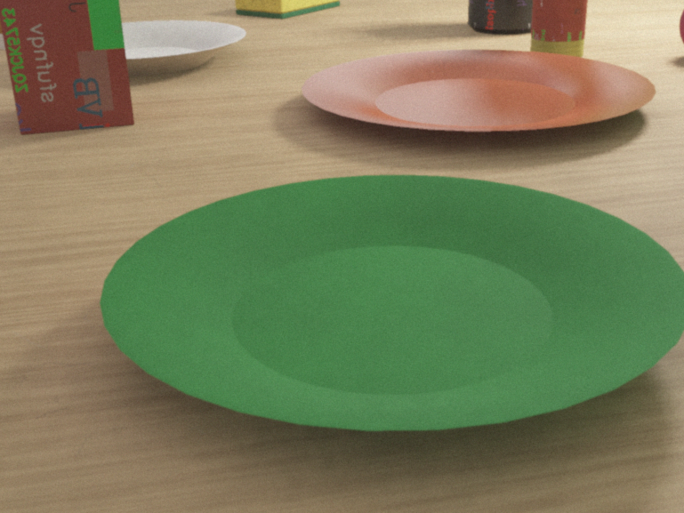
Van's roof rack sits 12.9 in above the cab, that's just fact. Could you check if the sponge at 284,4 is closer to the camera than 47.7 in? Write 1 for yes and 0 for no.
1
